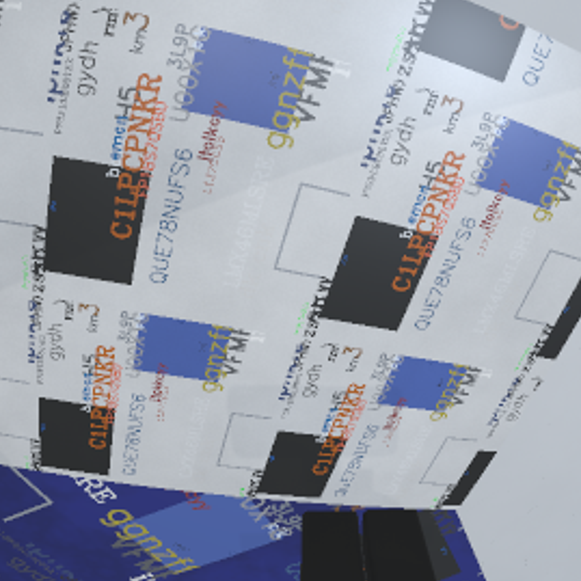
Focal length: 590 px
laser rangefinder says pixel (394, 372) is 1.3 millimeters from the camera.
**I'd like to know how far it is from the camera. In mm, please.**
Roughly 219 millimeters. The 1.3 millimeters figure must have the wrong number or unit.

